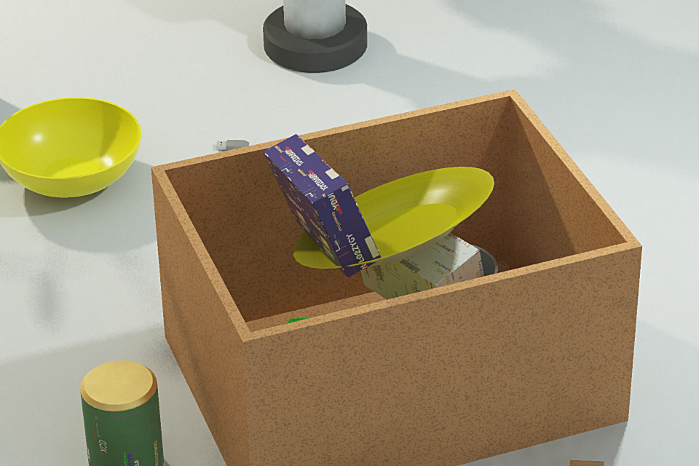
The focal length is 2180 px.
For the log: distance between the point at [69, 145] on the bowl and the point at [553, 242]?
Looks like 0.65 m.
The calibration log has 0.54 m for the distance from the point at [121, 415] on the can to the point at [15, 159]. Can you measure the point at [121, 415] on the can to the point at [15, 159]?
It comes to 0.54 m.
